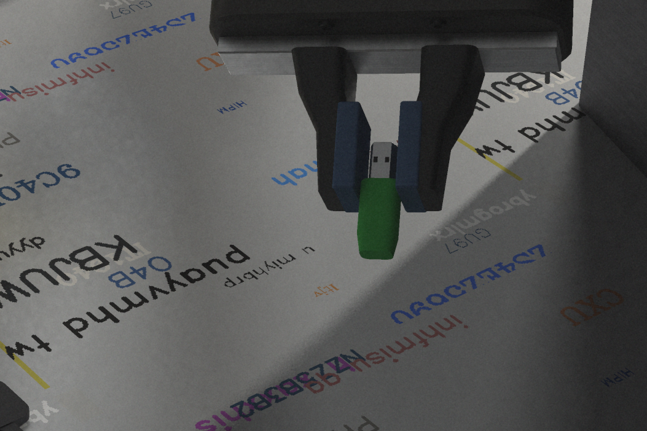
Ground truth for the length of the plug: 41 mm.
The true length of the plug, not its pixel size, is 41 mm.
